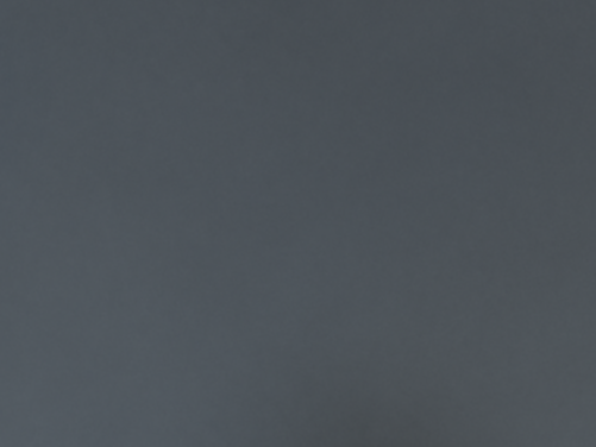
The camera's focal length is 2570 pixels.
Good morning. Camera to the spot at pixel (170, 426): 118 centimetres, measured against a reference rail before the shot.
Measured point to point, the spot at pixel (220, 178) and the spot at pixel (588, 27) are 19 centimetres apart.
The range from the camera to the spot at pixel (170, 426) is 118 centimetres.
